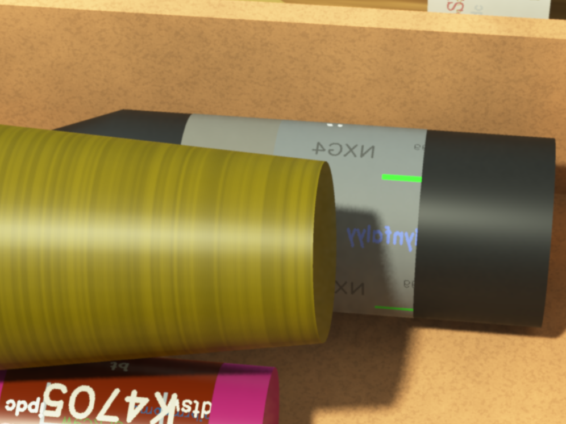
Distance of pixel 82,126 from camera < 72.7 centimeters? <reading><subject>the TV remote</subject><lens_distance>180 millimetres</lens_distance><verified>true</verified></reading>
yes

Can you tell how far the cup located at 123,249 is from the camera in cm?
49.7 centimeters

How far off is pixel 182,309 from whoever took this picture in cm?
50 centimeters

